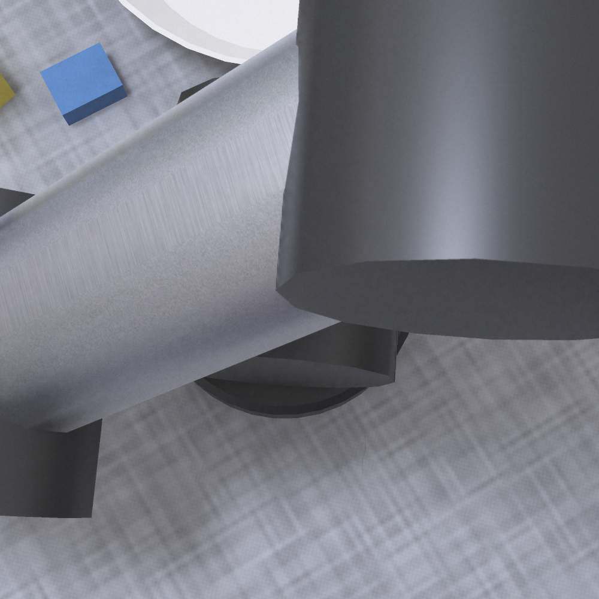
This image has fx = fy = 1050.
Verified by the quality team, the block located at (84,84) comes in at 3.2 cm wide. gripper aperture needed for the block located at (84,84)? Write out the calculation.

Actual size ≈ 3.2 cm (from the question)
Answer: 3.2 cm
